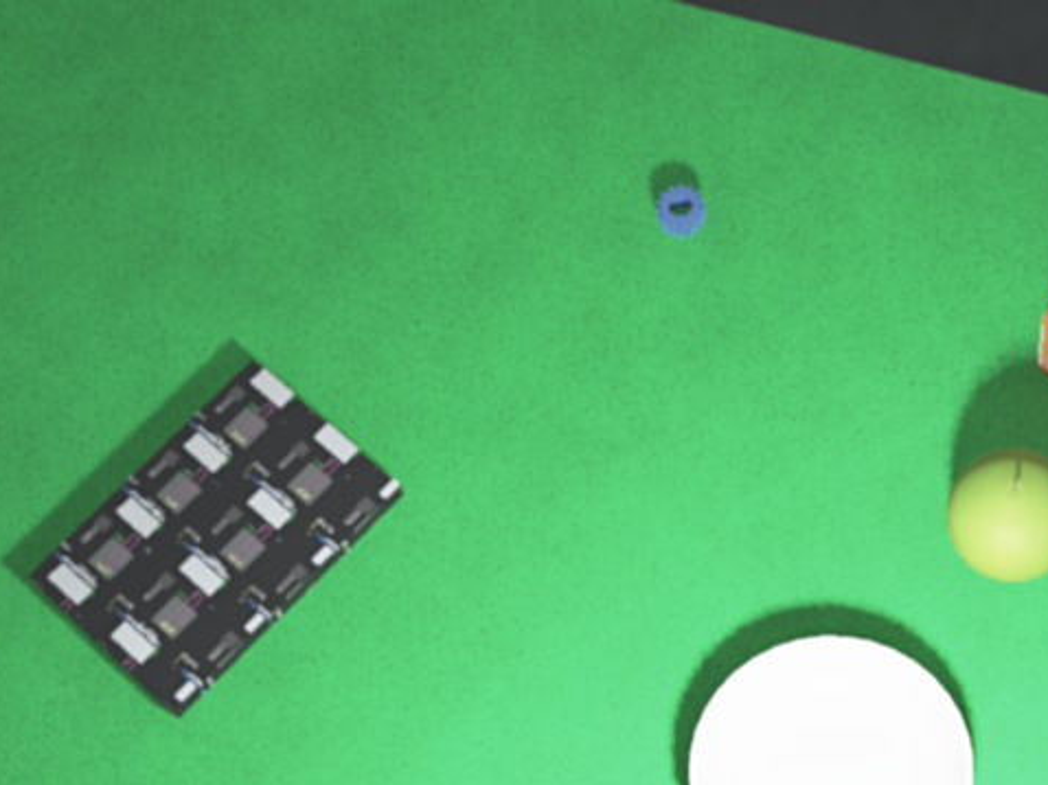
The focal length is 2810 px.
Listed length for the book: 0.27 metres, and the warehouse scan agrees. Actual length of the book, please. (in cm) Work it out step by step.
Physical span = 27.0 cm (given)
No estimate is needed, so the answer is 27.0 cm.
